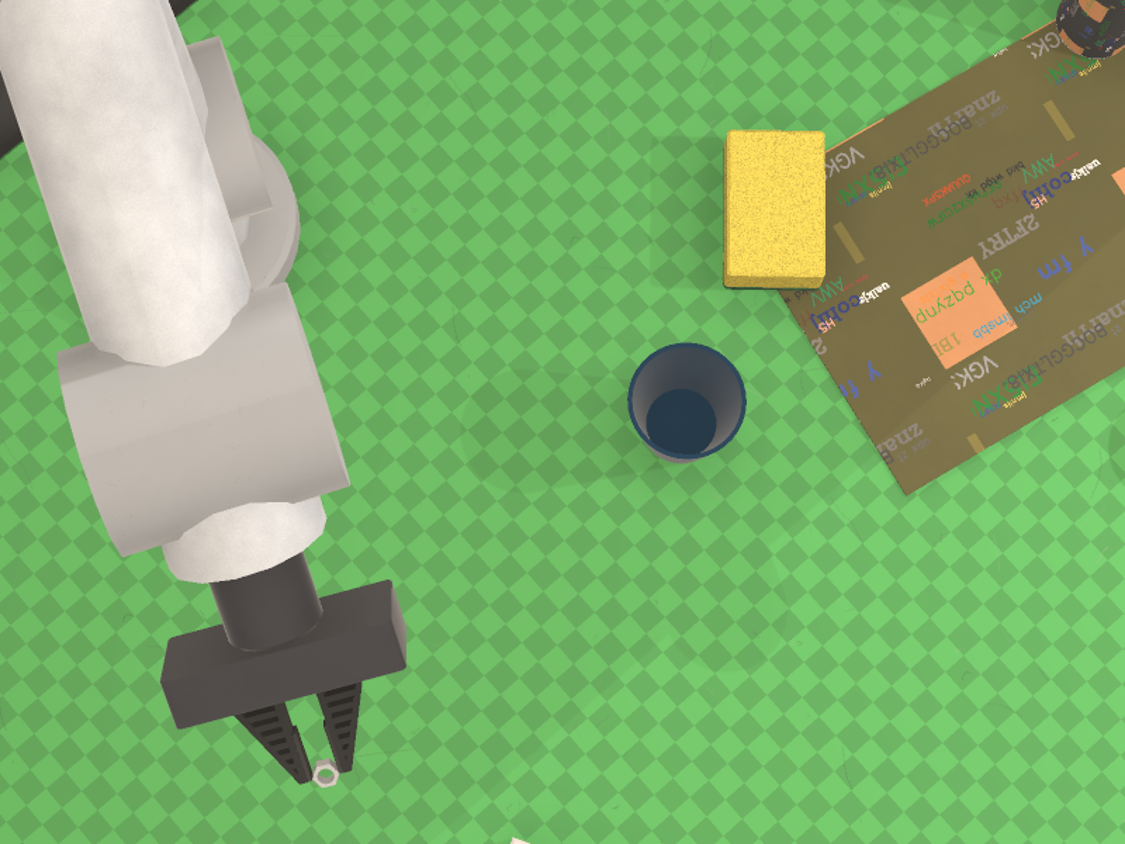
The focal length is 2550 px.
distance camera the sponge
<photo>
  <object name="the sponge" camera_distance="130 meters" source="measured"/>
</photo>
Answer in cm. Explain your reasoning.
130 meters can't be right, so I'll go by the picture.
Physical size ≈ 6.6 cm
Edges: (723, 210), (824, 210)
Size in the image = 824 - 723 = 101 px
Depth = focal length × physical size / size in the image = 2550 × 6.6 / 101 = 166.6 cm
